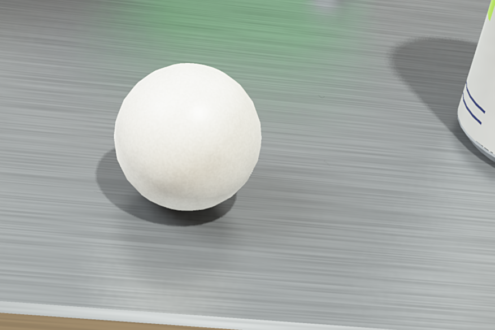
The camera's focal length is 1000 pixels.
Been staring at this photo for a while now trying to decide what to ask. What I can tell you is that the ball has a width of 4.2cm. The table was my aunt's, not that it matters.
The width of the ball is 4.2cm.
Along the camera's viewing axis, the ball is 27.3cm out.
